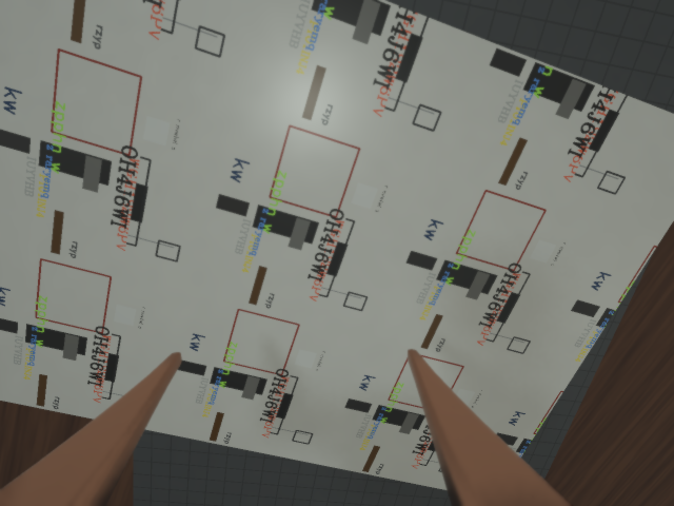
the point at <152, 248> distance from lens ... 180 millimetres
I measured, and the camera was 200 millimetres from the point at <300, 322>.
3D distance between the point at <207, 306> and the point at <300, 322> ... 41 millimetres
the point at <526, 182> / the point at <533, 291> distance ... 51 millimetres
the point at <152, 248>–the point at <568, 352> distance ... 198 millimetres
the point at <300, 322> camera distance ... 200 millimetres
